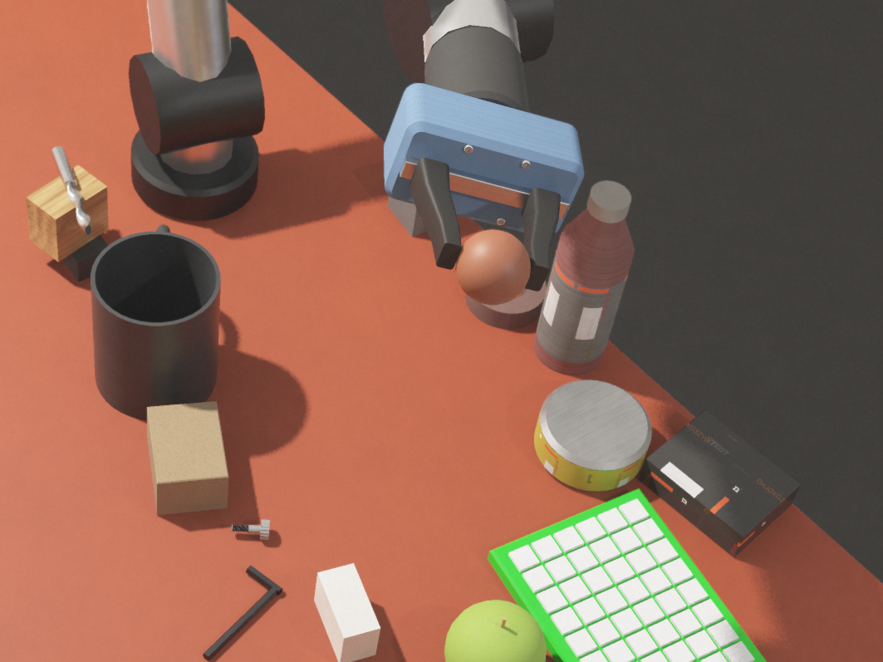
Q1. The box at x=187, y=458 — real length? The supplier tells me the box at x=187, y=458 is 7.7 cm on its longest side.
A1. 7.7 cm

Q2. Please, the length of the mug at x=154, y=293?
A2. 12.6 cm

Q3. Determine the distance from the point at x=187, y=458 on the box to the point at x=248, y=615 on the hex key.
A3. 12 cm

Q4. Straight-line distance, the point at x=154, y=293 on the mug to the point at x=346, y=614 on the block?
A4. 30.5 cm

